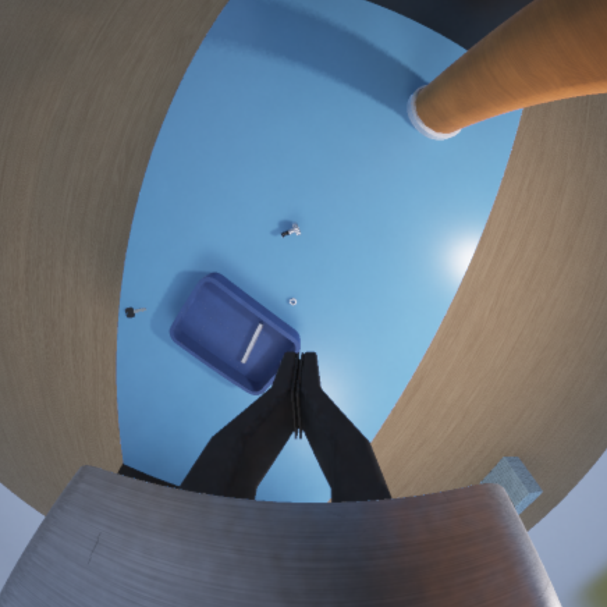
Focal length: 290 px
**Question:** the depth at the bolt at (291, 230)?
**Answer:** 0.387 metres.

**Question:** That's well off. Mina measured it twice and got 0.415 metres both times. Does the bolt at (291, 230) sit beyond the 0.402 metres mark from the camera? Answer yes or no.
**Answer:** Yes.

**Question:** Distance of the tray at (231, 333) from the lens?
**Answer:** 0.478 metres.

